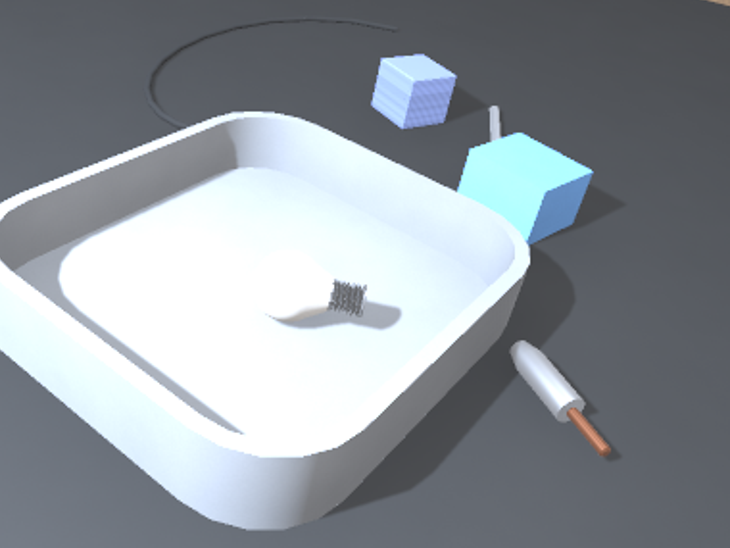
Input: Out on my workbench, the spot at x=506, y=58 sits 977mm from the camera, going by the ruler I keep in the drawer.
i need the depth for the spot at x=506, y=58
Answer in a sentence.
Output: The depth is 977mm.
